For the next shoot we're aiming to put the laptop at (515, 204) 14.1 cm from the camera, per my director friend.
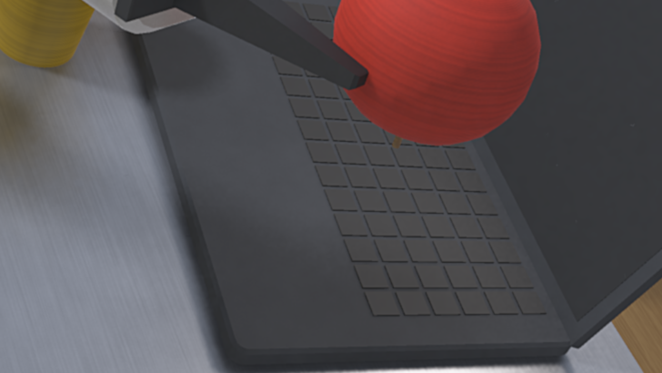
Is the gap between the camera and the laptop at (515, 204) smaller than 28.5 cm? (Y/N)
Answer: N
